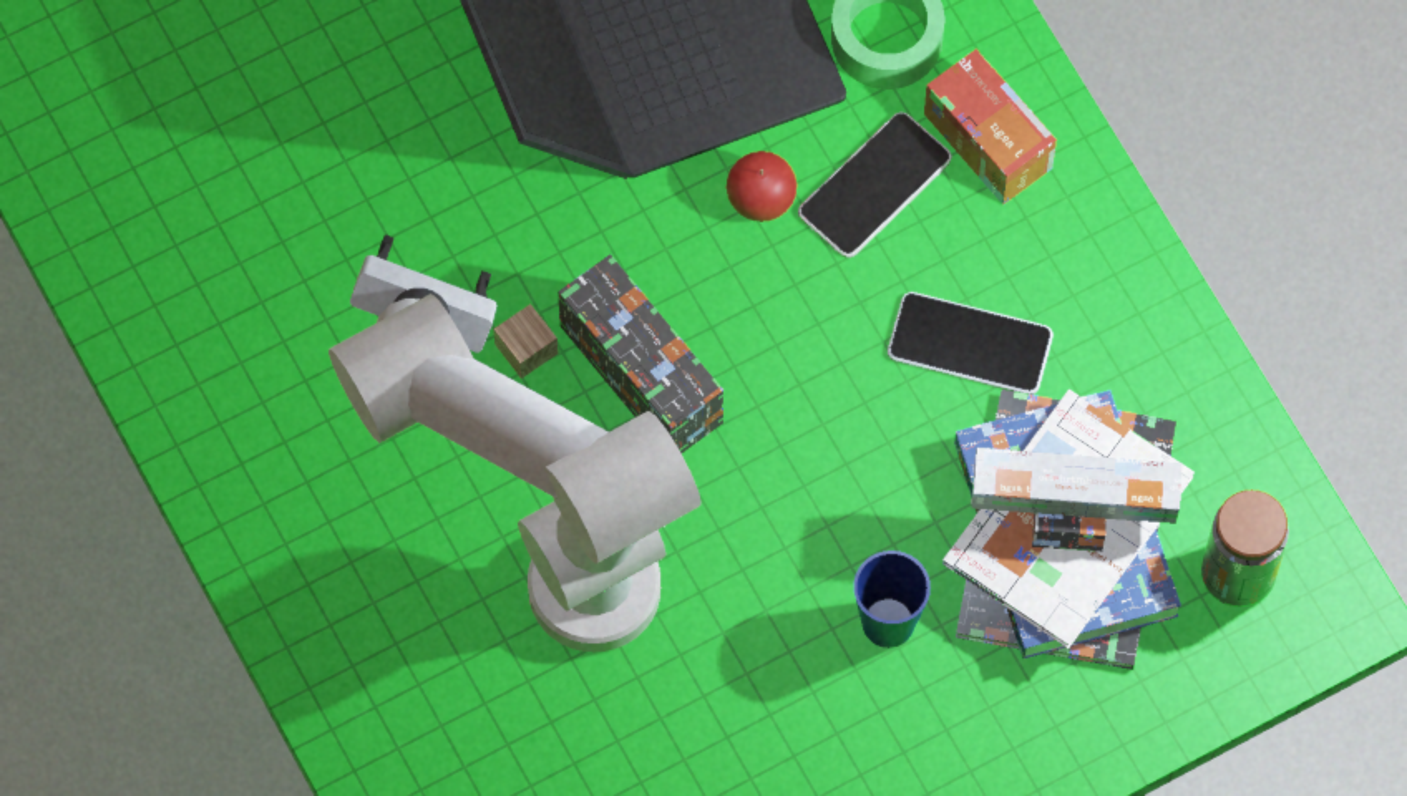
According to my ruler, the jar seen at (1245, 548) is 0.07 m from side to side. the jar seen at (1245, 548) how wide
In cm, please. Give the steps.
Real span ≈ 7.0 cm, as given
So the width is 7.0 cm.
